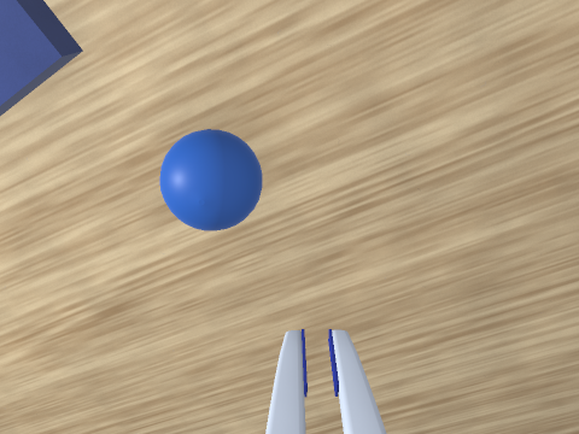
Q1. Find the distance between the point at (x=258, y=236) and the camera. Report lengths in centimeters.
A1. It's about 29.3 cm away.

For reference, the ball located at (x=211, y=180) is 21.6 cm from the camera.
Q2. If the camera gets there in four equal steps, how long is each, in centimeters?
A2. That would be 5.4 cm.

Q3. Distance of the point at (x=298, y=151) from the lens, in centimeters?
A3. 26.4 cm.

